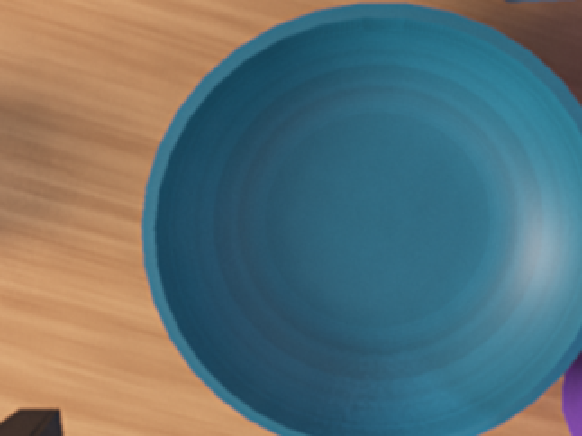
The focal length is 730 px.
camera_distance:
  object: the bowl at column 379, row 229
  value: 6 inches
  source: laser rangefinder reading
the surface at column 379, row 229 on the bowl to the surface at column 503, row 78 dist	1.6 inches
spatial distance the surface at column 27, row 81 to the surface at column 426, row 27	3.2 inches
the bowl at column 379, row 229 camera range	6 inches
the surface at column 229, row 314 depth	6 inches
